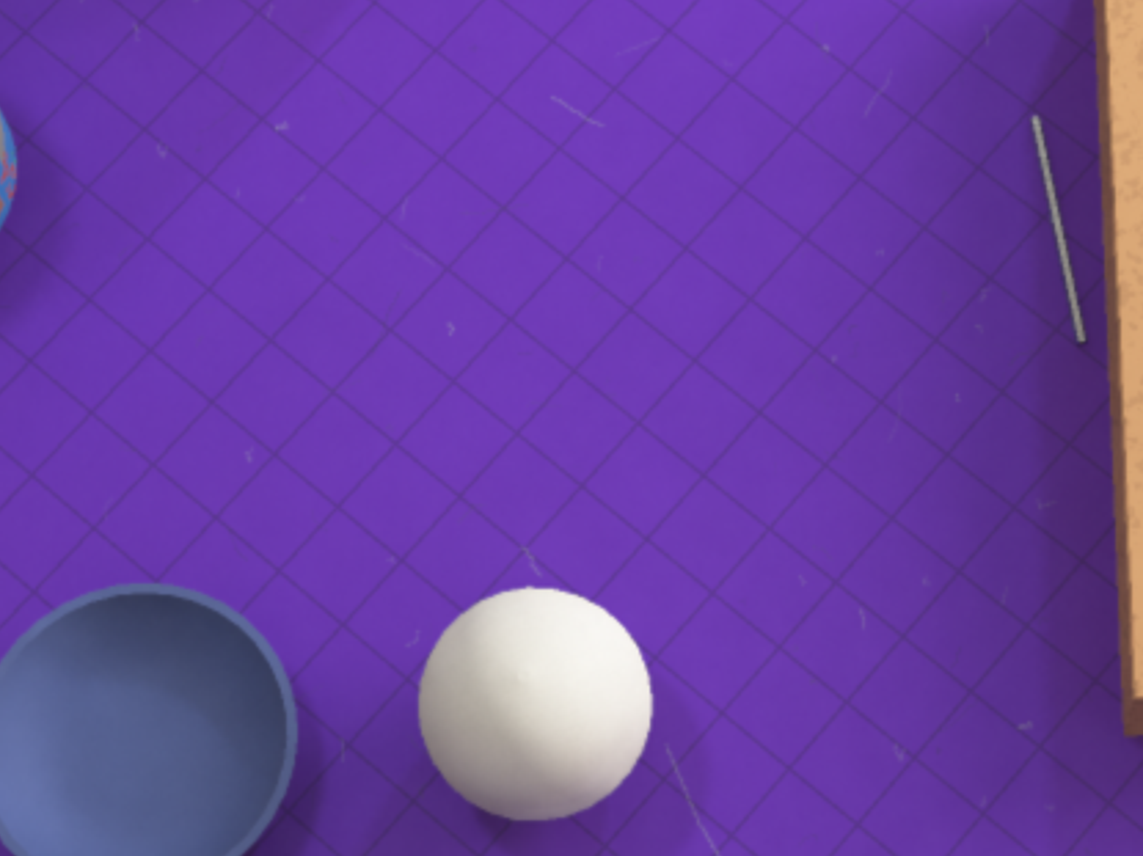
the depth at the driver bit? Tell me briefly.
42.9 inches from the camera.
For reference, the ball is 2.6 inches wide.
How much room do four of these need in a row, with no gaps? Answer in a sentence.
It works out to 10.4 inches.
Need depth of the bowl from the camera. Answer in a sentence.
That's 41.7 inches.
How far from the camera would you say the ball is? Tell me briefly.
Depth: 39.2 inches.
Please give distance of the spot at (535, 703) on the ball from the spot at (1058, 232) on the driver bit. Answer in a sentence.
I get 9.2 inches.
